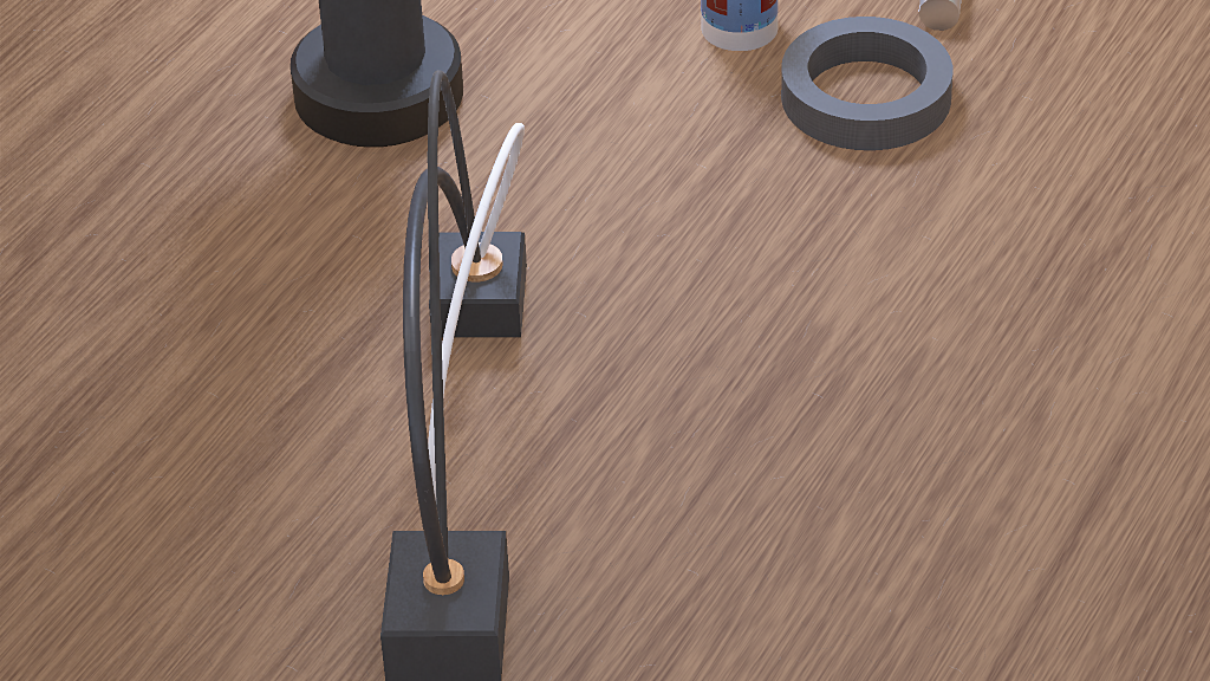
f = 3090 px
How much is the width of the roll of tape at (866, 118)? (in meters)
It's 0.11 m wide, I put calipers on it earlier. 0.11 m.
